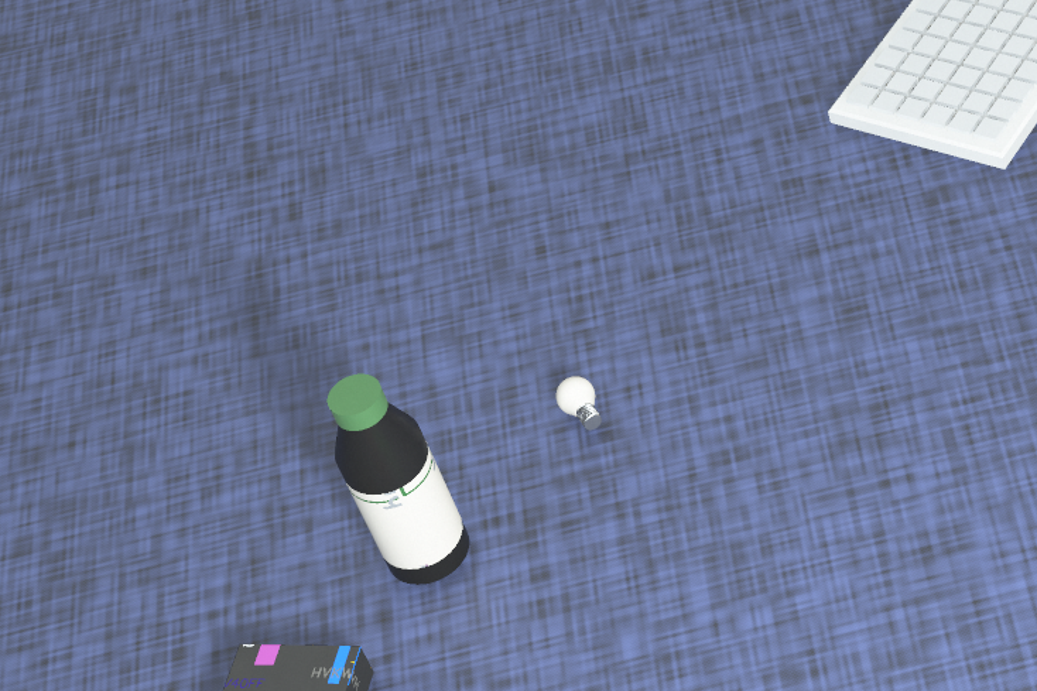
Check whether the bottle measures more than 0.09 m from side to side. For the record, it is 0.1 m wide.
yes
